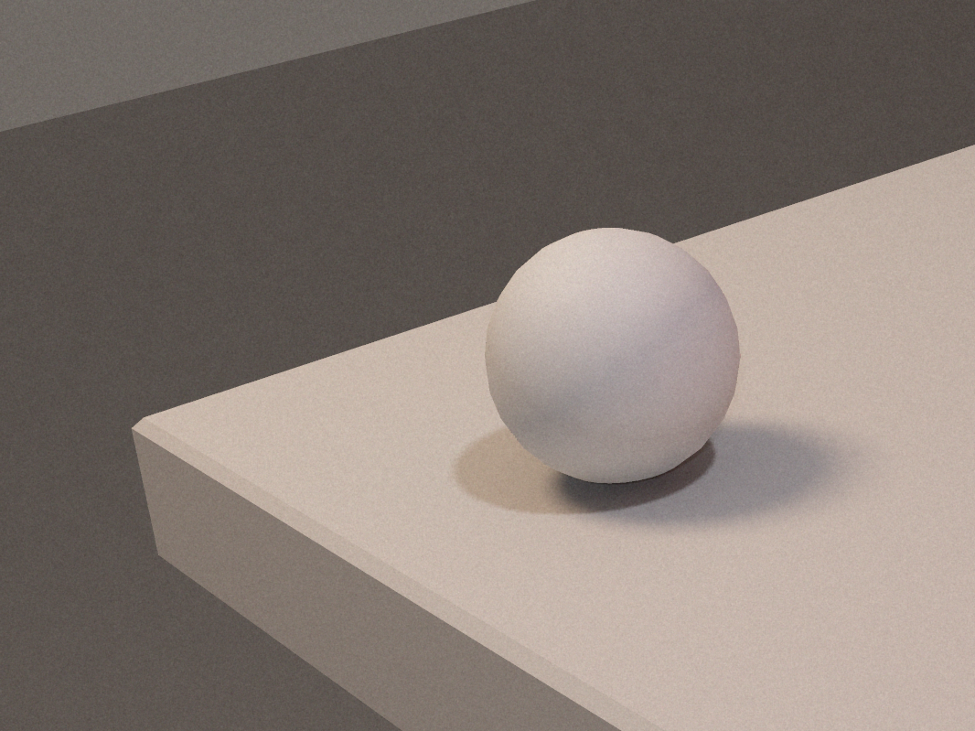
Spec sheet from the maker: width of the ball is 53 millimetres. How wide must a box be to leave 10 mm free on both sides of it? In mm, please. 73 mm
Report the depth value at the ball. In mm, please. 422 mm
